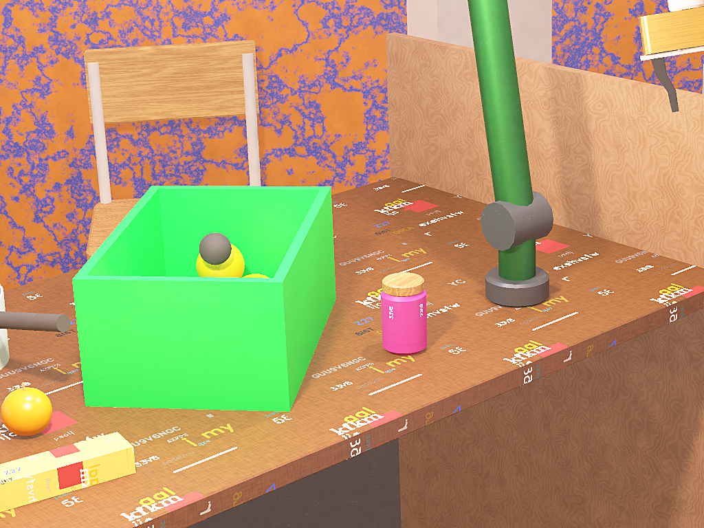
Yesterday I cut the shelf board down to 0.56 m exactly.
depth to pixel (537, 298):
2.28 m
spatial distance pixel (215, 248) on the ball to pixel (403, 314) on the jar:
0.27 m
